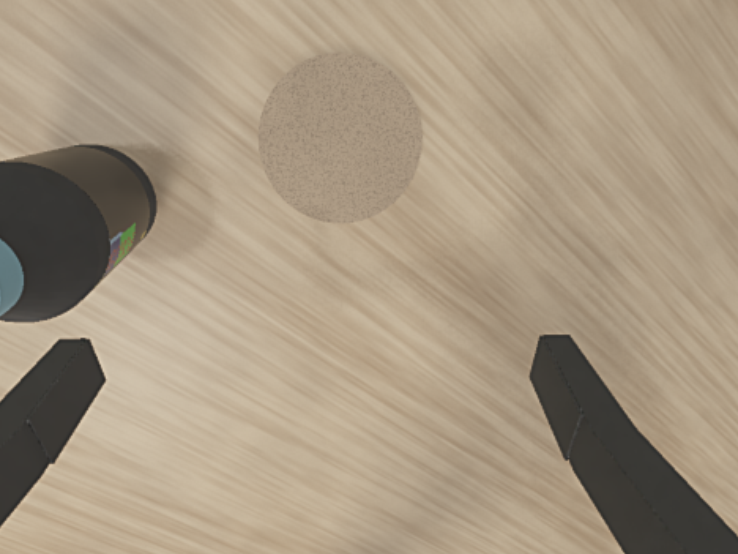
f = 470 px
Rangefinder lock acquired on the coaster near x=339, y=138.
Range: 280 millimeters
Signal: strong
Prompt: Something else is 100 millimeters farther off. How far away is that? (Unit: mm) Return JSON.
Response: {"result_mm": 380}

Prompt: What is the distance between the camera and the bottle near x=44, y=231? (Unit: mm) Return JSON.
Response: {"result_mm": 169}

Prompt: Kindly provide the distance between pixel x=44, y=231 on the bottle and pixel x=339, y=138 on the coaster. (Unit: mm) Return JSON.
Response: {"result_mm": 164}

